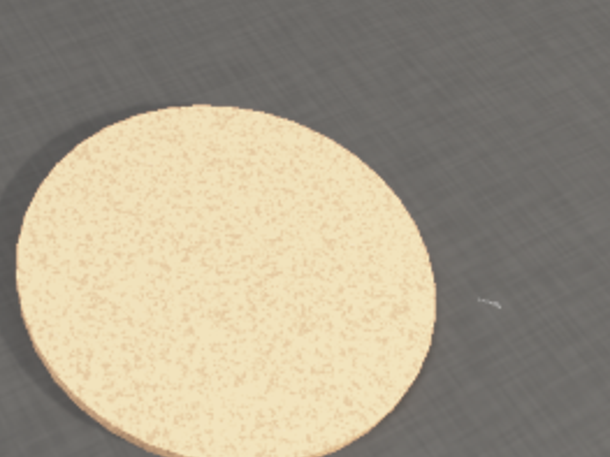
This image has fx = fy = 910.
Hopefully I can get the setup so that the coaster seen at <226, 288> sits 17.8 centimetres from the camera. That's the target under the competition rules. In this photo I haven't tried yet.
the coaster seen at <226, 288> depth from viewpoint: 21.6 centimetres
